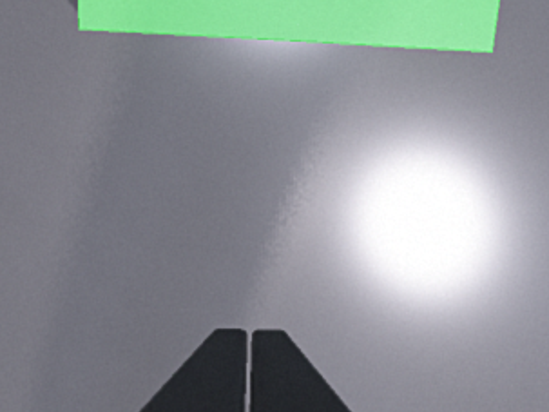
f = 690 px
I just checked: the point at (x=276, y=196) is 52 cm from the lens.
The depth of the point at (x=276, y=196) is 52 cm.
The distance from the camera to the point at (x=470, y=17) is 44.4 cm.
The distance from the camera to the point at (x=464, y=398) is 57.5 cm.
